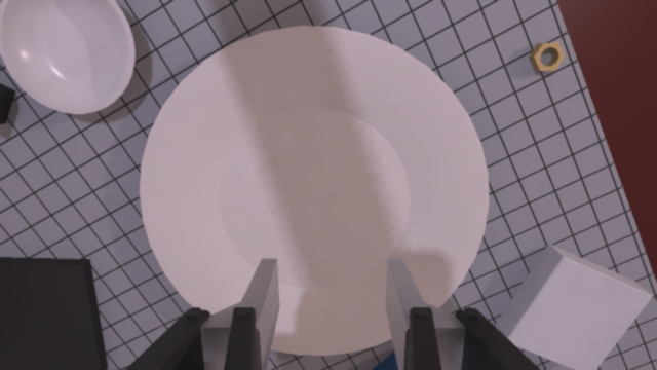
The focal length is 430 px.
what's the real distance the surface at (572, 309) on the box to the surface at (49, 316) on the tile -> ~37.7cm
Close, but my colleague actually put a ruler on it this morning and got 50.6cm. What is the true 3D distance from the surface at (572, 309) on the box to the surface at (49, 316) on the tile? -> I get 50.6cm.
